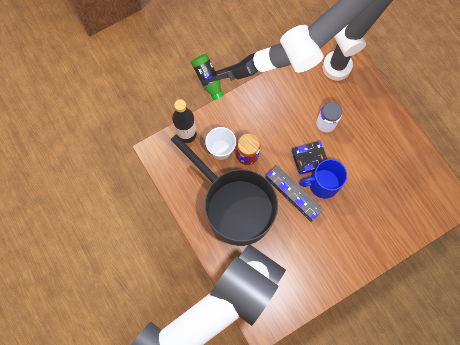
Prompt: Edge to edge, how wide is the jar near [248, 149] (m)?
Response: 0.06 meters

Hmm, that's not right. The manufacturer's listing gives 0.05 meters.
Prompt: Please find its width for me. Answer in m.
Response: 0.05 meters

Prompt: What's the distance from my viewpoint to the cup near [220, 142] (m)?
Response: 1.24 meters

